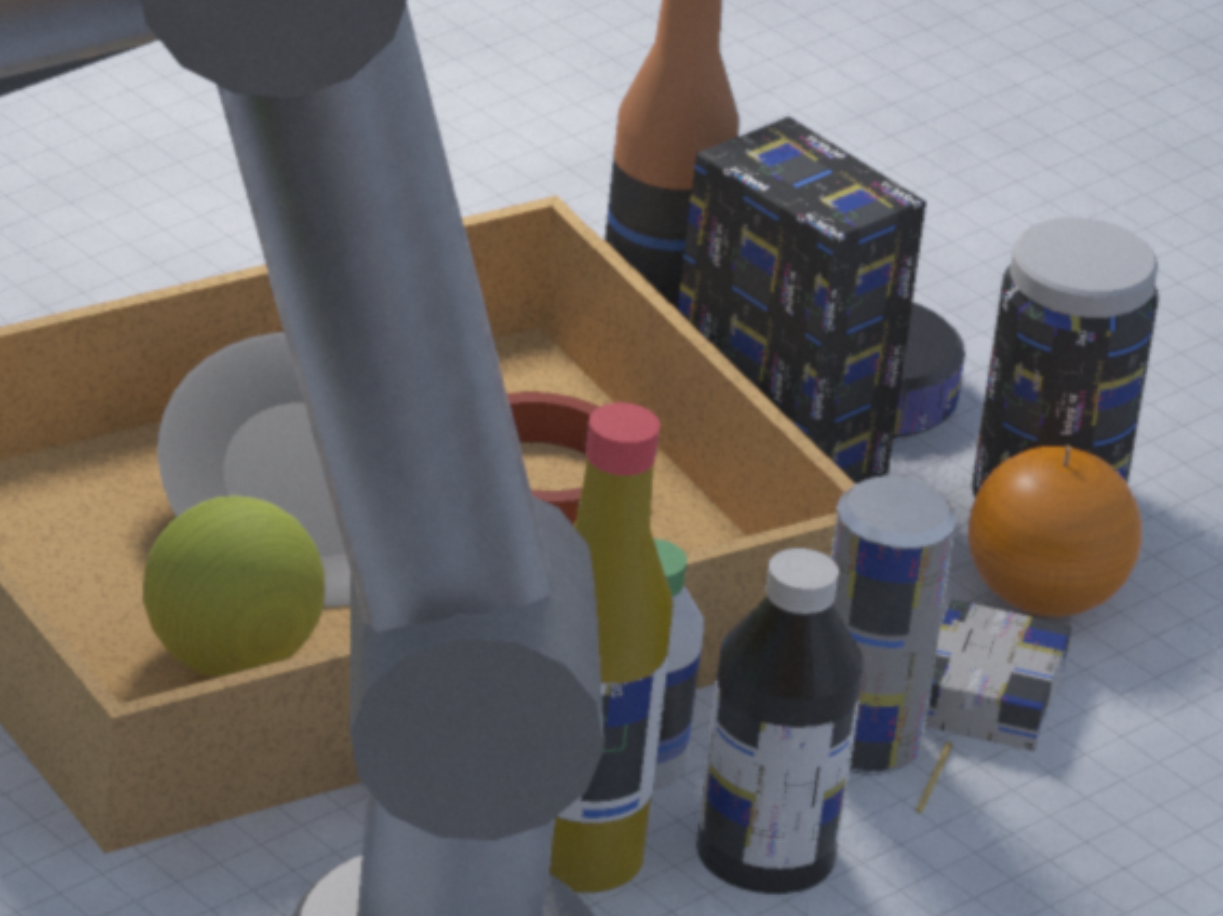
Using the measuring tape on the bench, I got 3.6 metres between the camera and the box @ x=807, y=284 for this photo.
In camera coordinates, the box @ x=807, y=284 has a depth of 3.6 metres.
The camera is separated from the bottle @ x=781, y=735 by 3.3 metres.
